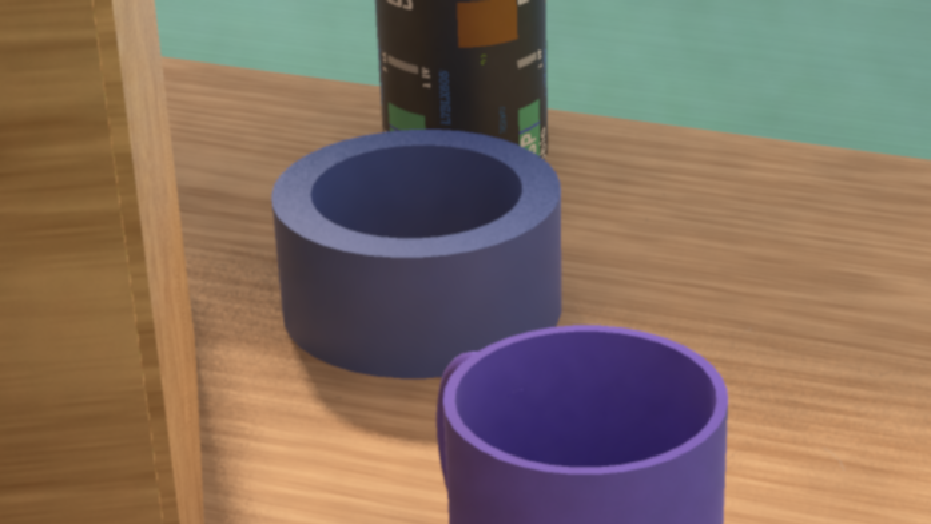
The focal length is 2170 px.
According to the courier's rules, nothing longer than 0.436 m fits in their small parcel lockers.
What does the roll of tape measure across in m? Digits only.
0.1
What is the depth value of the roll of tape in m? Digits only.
0.743
